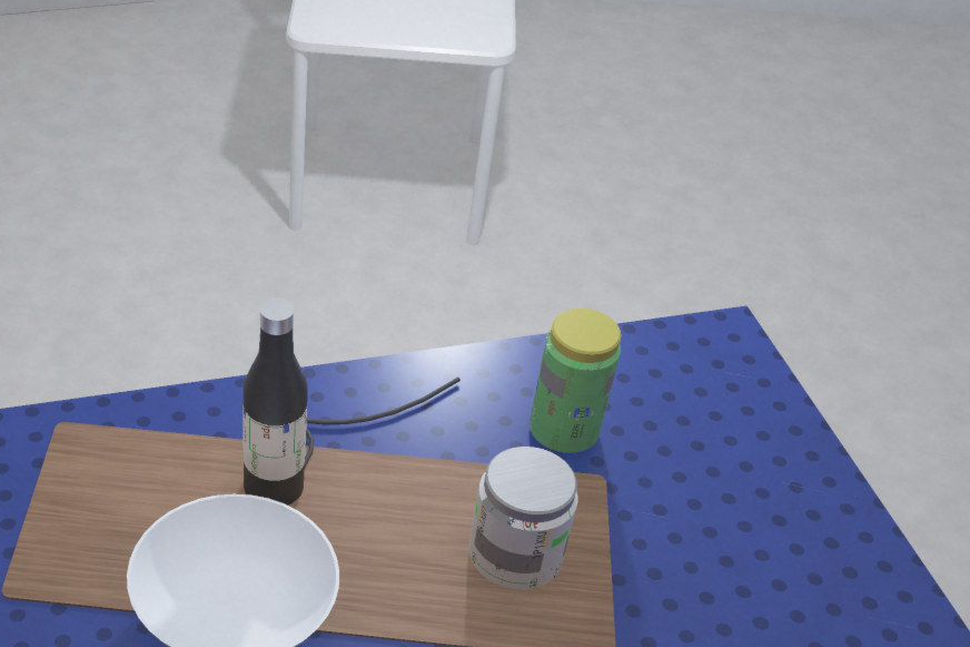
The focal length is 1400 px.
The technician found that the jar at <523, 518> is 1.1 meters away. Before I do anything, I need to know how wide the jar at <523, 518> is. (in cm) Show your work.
Depth ≈ 110.0 cm (as stated)
Endpoints: (476, 506), (570, 529)
Size in pixels = √((570 − 476)² + (529 − 506)²) = 97 px
Physical size = depth × size in pixels ÷ focal length = 110.0 × 97 ÷ 1400 = 7.6 cm
